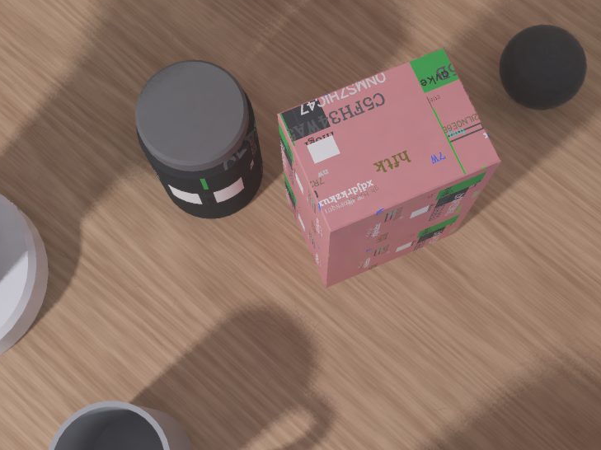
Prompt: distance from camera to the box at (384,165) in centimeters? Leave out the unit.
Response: 45.9

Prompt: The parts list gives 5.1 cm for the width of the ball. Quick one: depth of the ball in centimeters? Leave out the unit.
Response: 54.7

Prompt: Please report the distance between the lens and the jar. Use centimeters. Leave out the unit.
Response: 47.2

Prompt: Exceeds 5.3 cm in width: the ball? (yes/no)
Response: No

